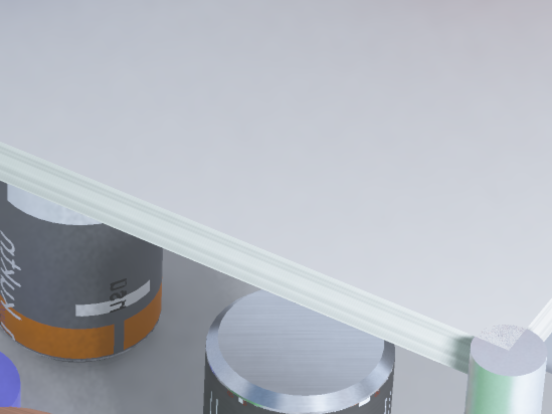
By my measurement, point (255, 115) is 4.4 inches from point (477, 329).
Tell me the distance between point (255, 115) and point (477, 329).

4.4 inches

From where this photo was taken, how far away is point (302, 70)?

47.3 inches

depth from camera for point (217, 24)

48 inches

